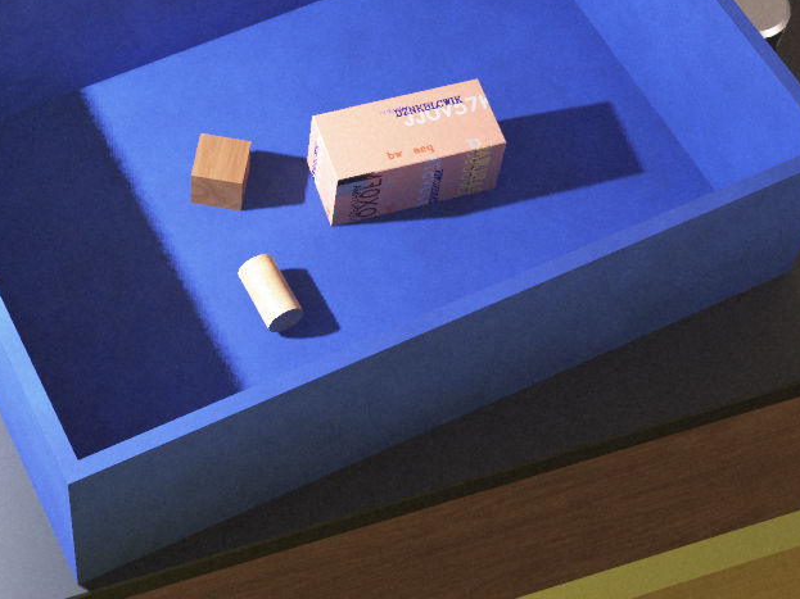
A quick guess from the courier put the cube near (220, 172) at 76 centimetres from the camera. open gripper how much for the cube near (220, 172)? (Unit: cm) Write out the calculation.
Depth ≈ 149.1 cm
Endpoints: (192, 167), (247, 176)
Size in pixels = √((247 − 192)² + (176 − 167)²) = 56 px
Focal length ≈ 1930 px
Real size = depth × size in pixels / focal length = 149.1 × 56 / 1930 = 4.3 cm
